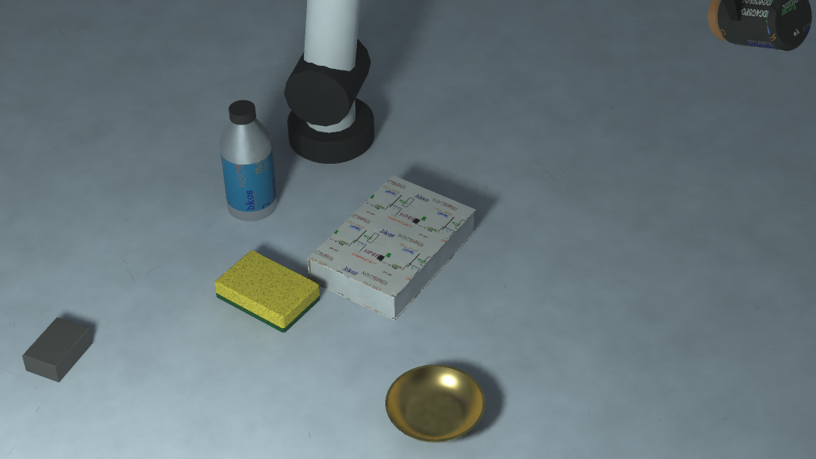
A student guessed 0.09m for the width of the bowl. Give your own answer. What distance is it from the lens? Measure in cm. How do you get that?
Real span ≈ 10.1 cm
Opposite edges: (385, 403), (485, 403)
Span in pixels = 485 - 385 = 100 px
Focal length ≈ 1400 px
Depth = focal length * real span / span in pixels = 1400 * 10.1 / 100 = 141.4 cm
